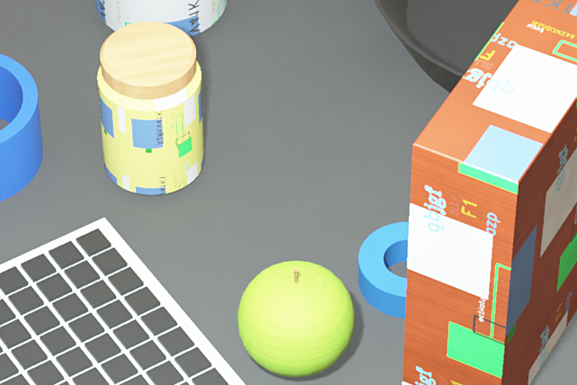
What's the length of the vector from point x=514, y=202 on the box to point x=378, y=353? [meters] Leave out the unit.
0.21
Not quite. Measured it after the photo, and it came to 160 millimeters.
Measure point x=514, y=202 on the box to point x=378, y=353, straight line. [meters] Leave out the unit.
0.16
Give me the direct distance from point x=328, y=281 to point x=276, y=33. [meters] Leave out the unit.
0.22
